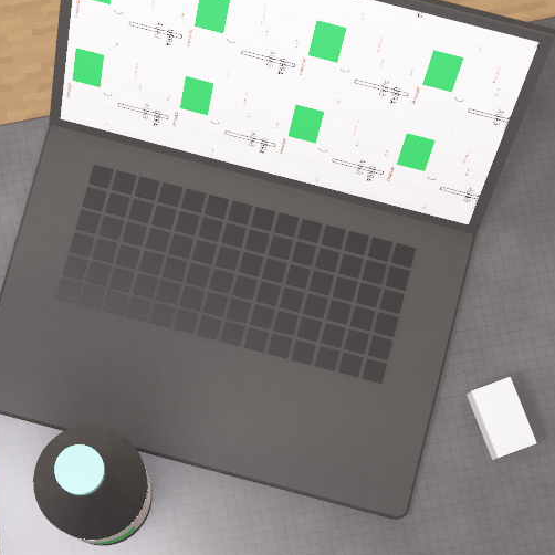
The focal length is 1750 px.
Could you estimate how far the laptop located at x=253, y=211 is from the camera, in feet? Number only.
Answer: 4.5
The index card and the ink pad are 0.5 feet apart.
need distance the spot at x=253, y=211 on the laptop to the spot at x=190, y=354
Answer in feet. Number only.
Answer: 0.4
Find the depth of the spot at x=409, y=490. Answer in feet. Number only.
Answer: 4.4
